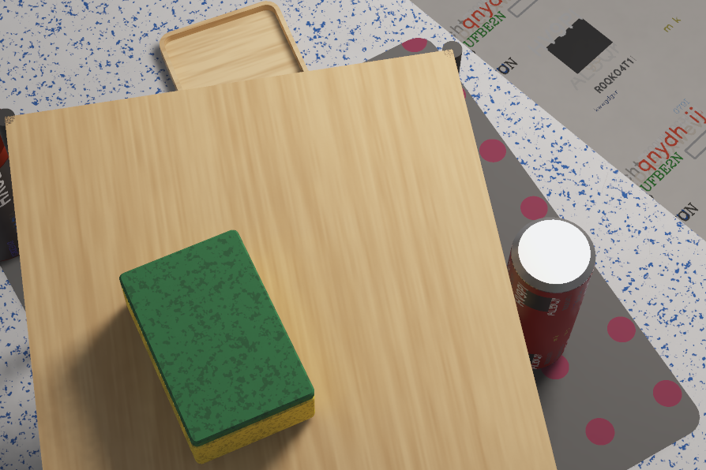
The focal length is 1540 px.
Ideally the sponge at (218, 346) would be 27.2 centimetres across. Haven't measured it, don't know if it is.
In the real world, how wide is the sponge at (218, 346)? ~6.5 centimetres.
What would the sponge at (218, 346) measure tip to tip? ~10.3 centimetres.
